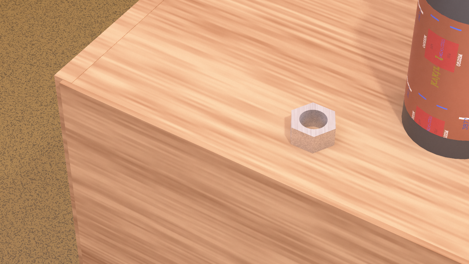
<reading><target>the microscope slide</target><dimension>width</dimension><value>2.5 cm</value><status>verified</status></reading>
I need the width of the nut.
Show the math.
Depth ≈ 67.0 cm
Edges: (290, 127), (335, 127)
Size in the image = 335 - 290 = 45 px
Focal length ≈ 1160 px
Actual size = depth * size in the image / focal length = 67.0 * 45 / 1160 = 2.6 cm
